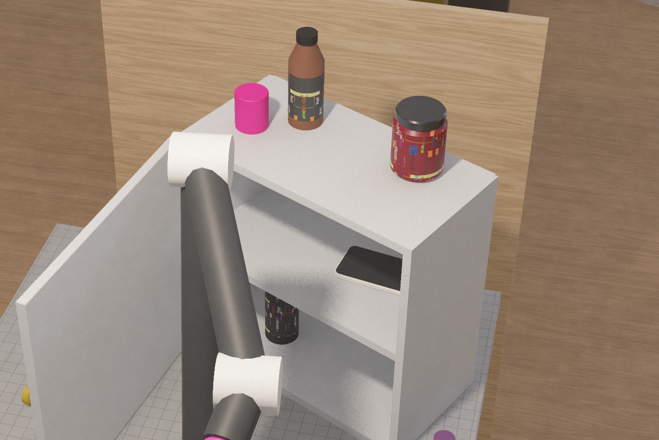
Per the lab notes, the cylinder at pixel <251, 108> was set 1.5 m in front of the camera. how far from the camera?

1.5 m

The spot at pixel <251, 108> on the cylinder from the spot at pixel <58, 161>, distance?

1.65 m

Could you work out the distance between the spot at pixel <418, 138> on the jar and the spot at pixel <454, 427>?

0.37 m

